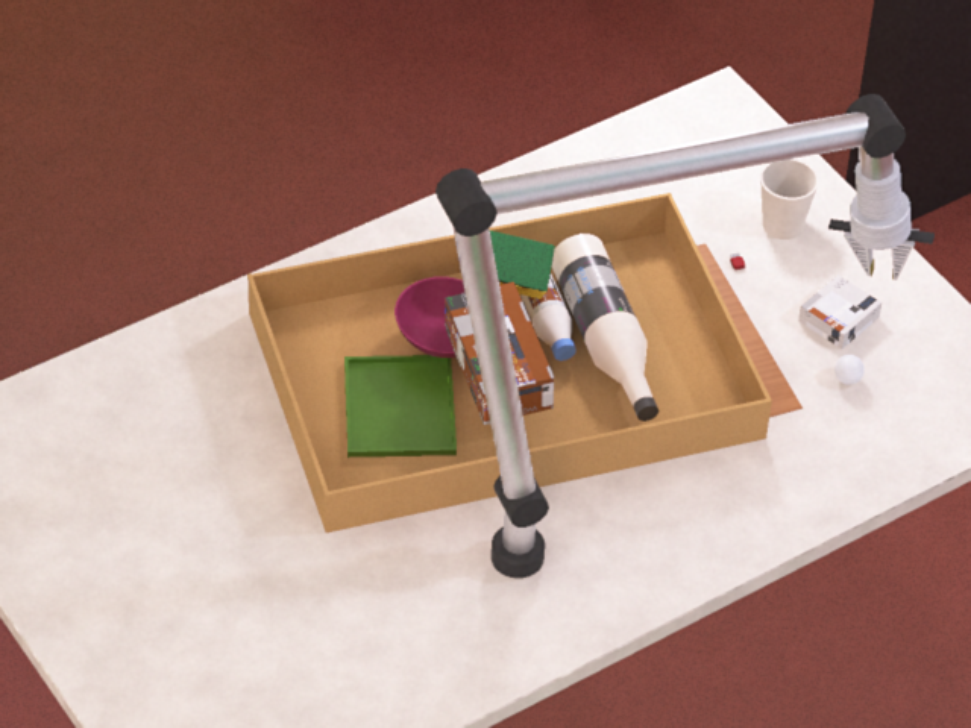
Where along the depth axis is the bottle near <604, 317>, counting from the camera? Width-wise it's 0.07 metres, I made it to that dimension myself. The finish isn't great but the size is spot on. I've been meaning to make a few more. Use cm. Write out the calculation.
Actual span: about 7.0 cm (your figure)
Edge pixels: (584, 340), (635, 317)
Span in pixels = sqrt((635 - 584)^2 + (340 - 317)^2) = 56 px
Focal length: about 3220 px
Distance from the camera = focal length * actual span / span in pixels = 3220 * 7.0 / 56 = 402.5 cm
